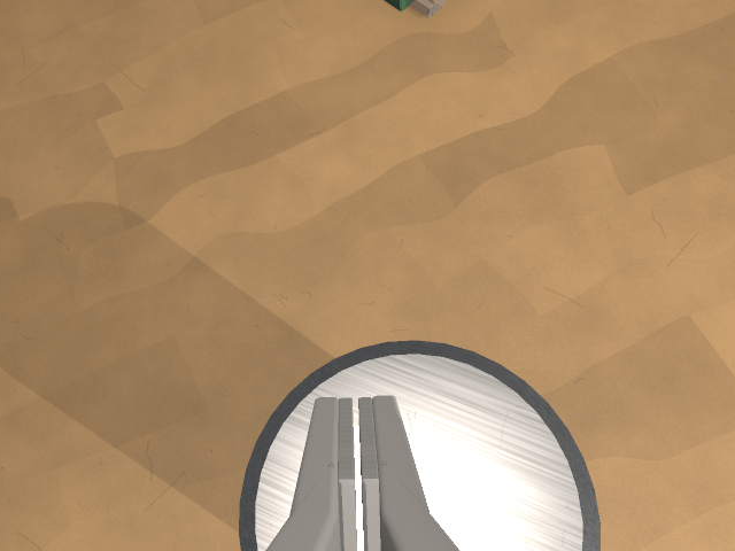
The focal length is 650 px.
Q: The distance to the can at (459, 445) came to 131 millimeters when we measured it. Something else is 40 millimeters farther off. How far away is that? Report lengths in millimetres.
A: That comes to 171 millimeters.
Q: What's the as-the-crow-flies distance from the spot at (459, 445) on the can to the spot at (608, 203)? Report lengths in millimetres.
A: The segment joining the spot at (459, 445) on the can and the spot at (608, 203) has a length of 199 millimeters.
